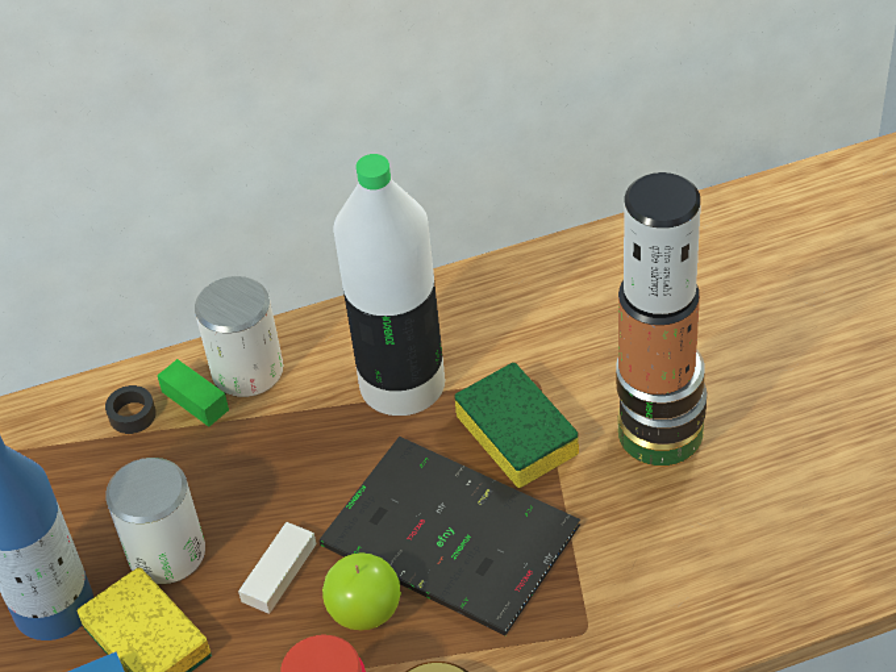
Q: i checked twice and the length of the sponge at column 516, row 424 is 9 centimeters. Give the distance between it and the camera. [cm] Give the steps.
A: Physical size = 9.0 cm (given)
Edges: (479, 380), (554, 467)
Size in pixels = sqrt((554 - 479)**2 + (467 - 380)**2) = 115 px
Focal length ~ 1900 px
Depth = focal length * physical size / size in pixels = 1900 * 9.0 / 115 = 148.7 cm
